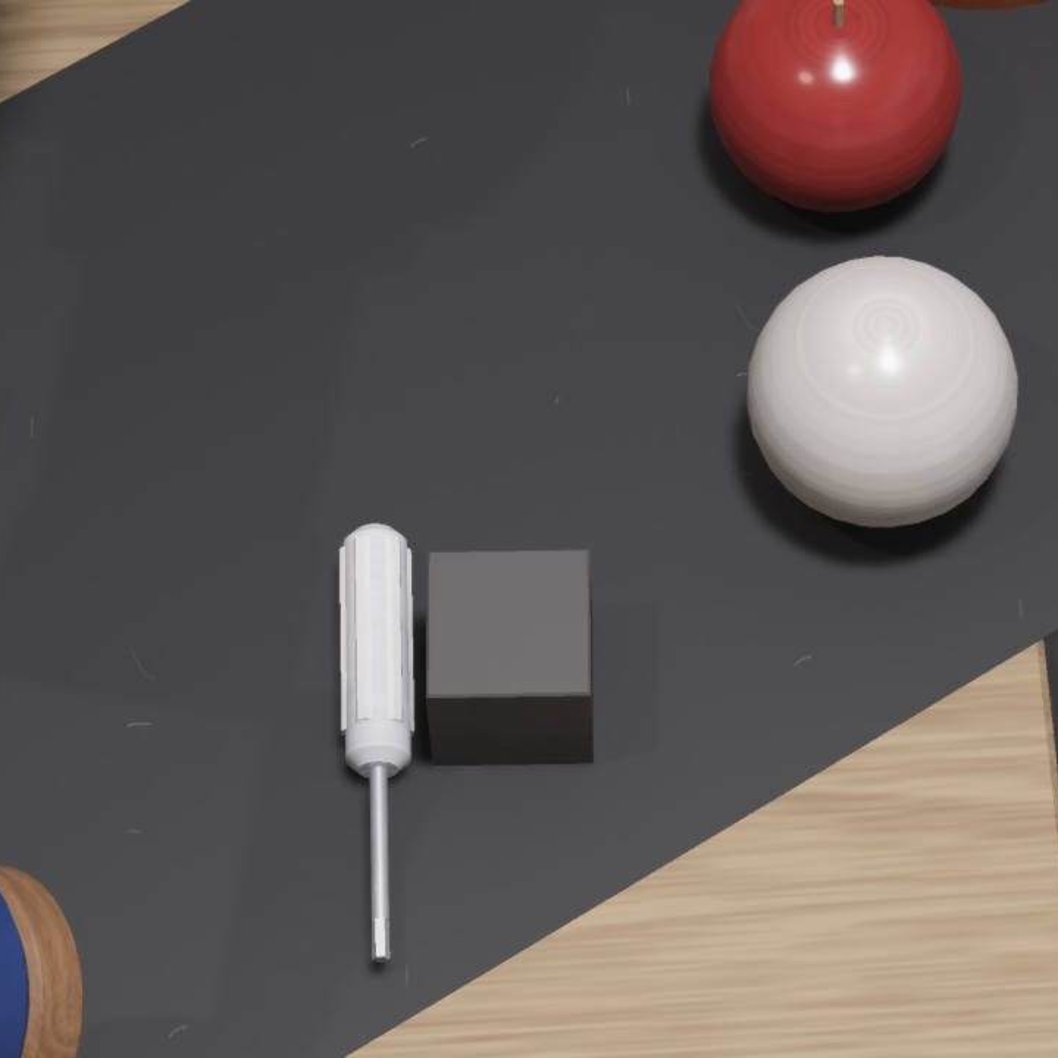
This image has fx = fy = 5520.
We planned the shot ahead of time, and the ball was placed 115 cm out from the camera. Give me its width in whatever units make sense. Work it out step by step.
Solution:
Distance from the camera = 115.0 cm (your figure)
Endpoints: (748, 384), (1016, 398)
Size in pixels = sqrt((1016 - 748)^2 + (398 - 384)^2) = 268 px
Physical size = distance from the camera * size in pixels / focal length = 115.0 * 268 / 5520 = 5.6 cm
